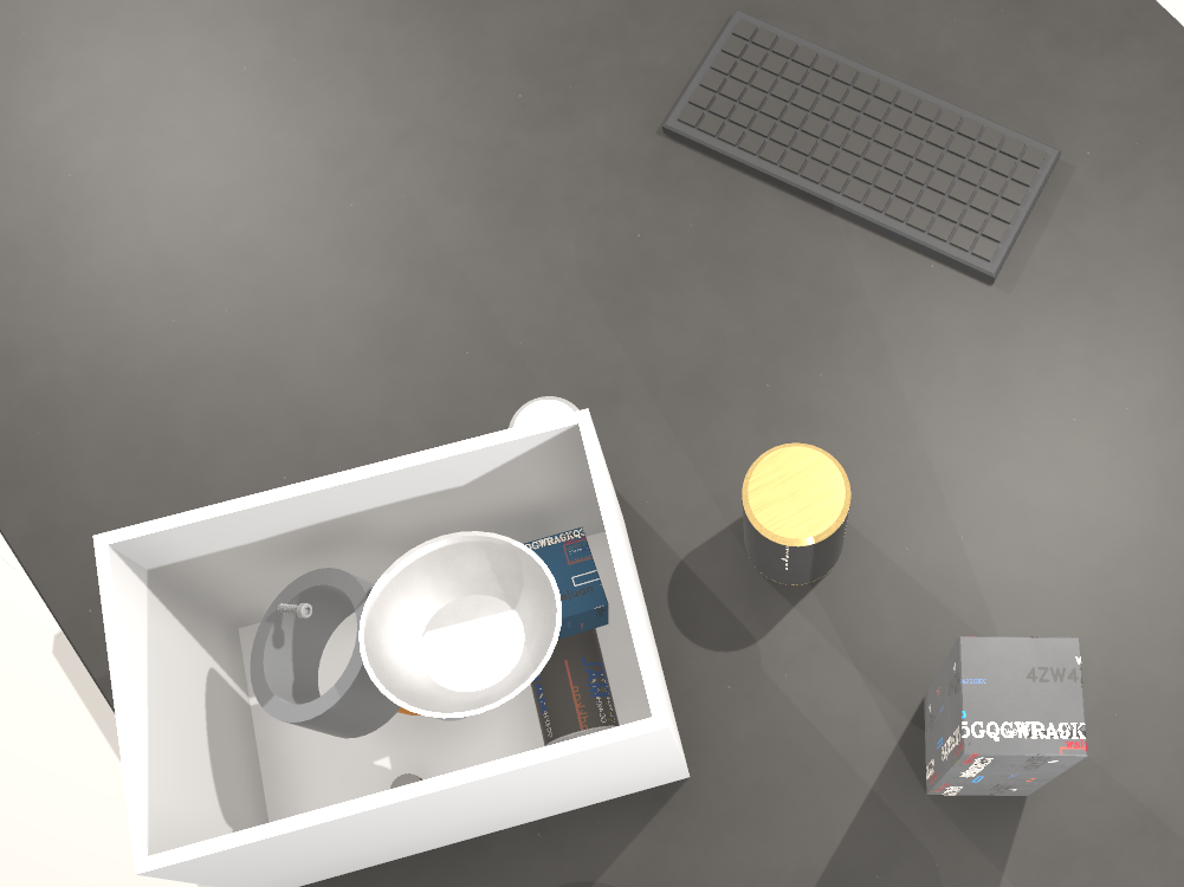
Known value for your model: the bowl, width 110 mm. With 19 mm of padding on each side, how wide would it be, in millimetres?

That comes to 148 mm.

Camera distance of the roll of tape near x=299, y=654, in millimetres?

The depth is 824 mm.

